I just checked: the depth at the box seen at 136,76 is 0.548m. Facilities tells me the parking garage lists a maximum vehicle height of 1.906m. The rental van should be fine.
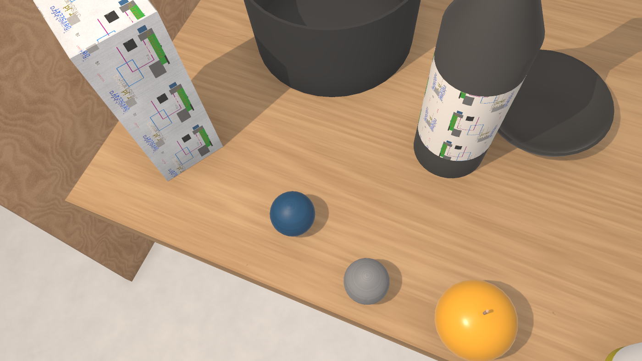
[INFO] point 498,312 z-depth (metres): 0.548
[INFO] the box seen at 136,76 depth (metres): 0.548
